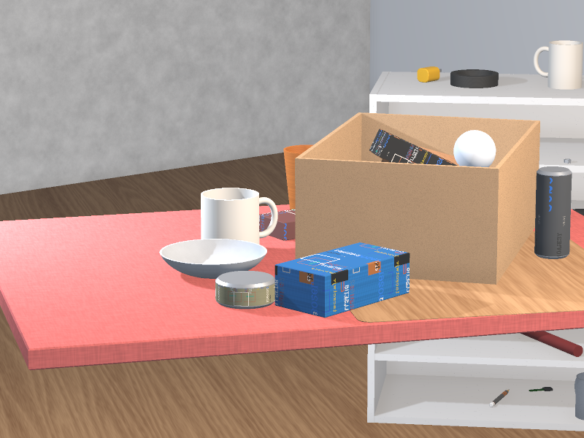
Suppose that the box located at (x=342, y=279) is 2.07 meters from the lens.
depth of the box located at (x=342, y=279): 2.07 meters
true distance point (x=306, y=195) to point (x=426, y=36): 3.1 meters
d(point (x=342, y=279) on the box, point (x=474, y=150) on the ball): 0.38 meters
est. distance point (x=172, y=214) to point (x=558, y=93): 0.8 meters
